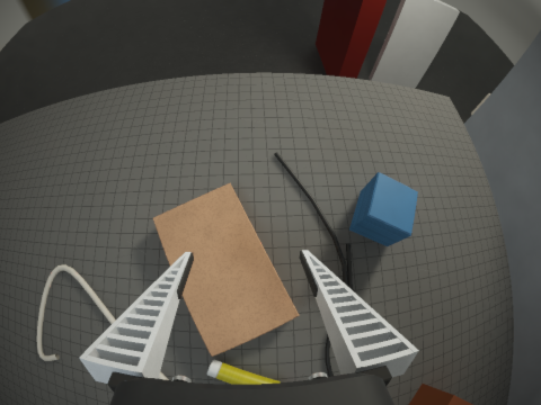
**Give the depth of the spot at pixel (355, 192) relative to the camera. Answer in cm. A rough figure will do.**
approximately 27 centimeters

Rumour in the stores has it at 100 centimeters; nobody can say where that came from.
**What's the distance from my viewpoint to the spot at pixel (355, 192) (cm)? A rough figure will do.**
approximately 27 centimeters

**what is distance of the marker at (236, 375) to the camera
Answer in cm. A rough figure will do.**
approximately 18 centimeters

